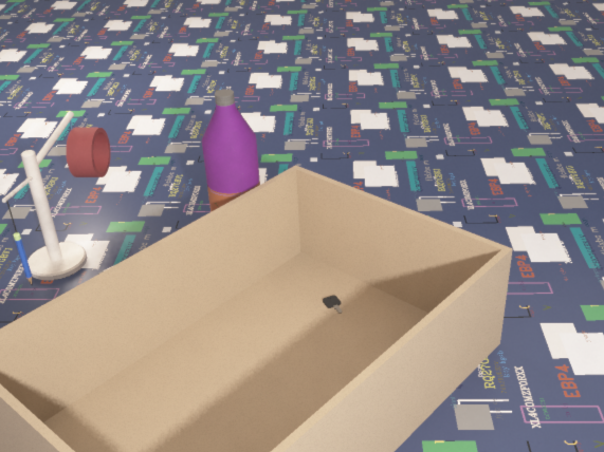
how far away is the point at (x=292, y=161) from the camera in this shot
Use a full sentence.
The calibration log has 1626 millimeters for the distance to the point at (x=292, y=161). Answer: The camera sees the point at (x=292, y=161) at a depth of 1626 millimeters.
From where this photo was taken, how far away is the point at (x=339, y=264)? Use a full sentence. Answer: In camera coordinates, the point at (x=339, y=264) has a depth of 1264 millimeters.
